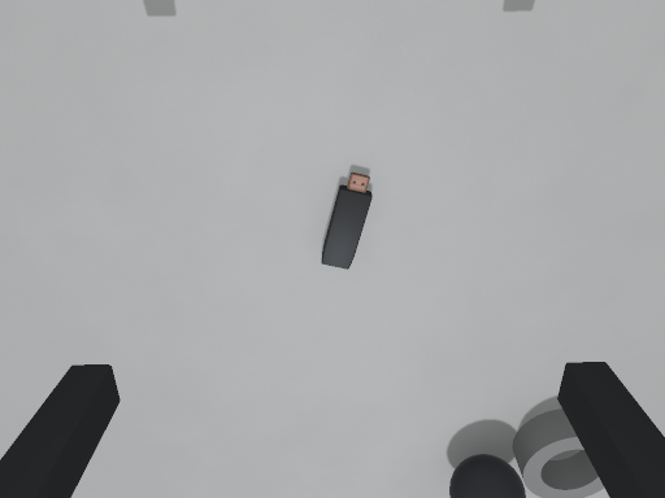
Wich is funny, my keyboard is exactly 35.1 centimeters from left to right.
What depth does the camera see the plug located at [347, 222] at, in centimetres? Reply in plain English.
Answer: Looks like 22.2 centimeters.
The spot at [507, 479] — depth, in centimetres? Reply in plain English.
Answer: About 27.3 centimeters.
